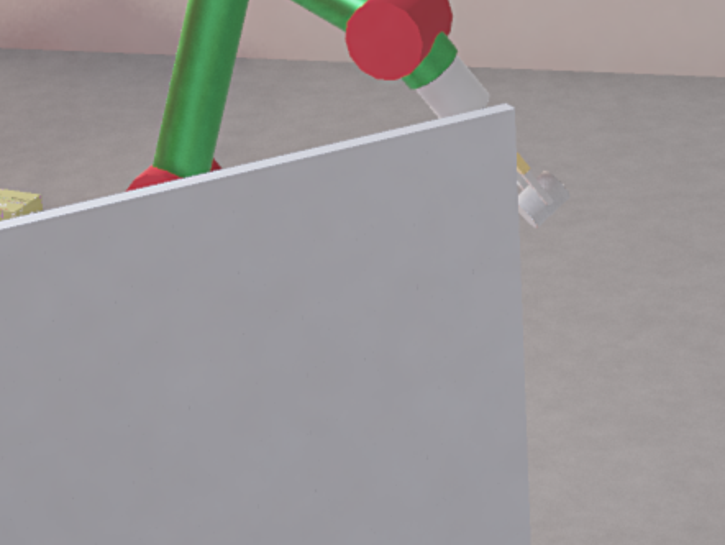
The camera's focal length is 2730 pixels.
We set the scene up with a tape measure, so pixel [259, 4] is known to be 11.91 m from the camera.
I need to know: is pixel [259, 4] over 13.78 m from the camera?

no

